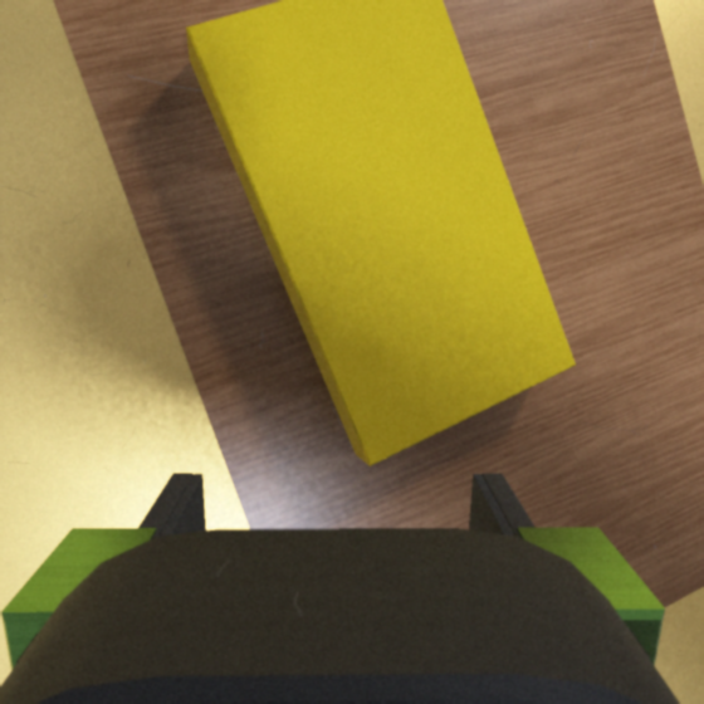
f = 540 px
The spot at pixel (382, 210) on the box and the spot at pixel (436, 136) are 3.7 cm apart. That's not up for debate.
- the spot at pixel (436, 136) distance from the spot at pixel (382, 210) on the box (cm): 3.7
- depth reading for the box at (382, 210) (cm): 20.5
